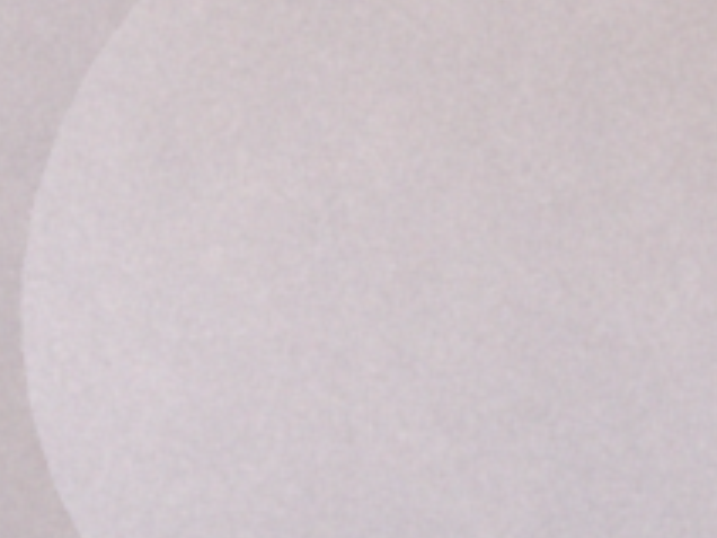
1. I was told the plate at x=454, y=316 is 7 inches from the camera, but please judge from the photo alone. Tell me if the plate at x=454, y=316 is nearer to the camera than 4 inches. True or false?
False
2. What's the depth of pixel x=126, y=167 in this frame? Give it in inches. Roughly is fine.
6
